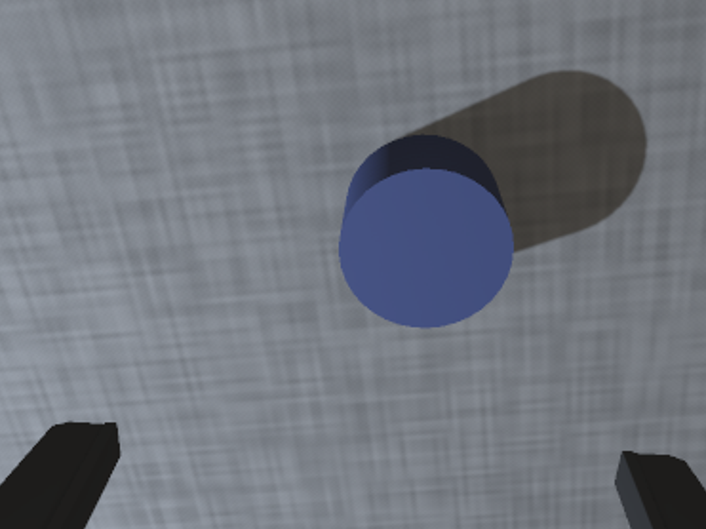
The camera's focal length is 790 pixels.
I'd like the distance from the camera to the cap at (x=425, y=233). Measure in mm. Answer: 168
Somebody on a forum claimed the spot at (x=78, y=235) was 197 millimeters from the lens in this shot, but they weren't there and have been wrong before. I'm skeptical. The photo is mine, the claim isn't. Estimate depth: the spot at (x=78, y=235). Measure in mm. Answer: 200
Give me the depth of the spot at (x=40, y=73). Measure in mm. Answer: 183
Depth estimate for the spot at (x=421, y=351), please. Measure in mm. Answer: 210
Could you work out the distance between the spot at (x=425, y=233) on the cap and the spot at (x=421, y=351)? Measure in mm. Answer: 51
